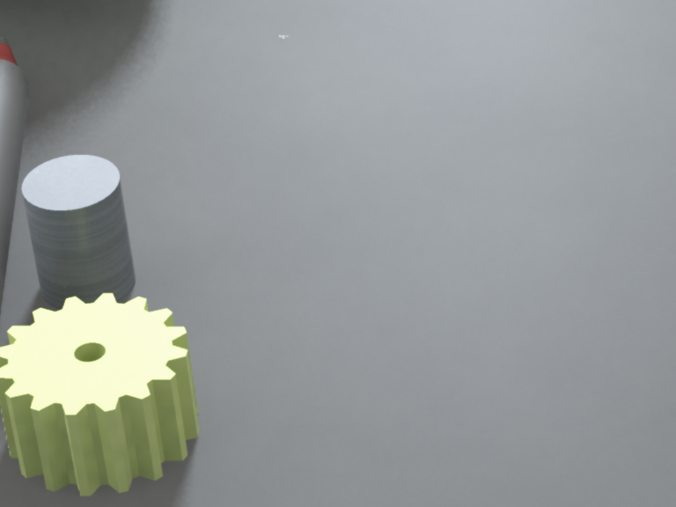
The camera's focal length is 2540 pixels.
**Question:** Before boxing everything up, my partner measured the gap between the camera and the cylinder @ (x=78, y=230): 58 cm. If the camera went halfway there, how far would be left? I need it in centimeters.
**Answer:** 29

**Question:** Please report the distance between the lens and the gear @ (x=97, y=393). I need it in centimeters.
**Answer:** 53.2

